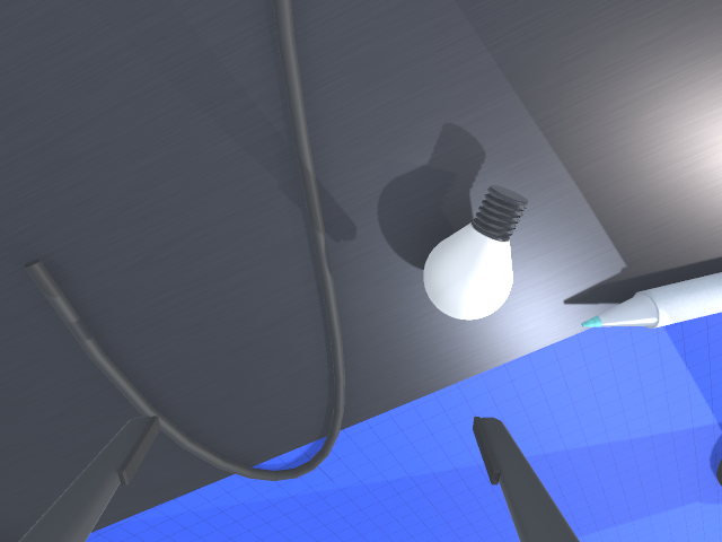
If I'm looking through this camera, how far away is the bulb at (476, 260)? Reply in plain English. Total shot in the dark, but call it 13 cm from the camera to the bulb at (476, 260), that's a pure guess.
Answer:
The depth at the bulb at (476, 260) is 11.7 cm.
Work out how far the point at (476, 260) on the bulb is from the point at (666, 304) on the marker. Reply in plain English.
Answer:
Going straight from the point at (476, 260) on the bulb to the point at (666, 304) on the marker covers 8.2 cm.
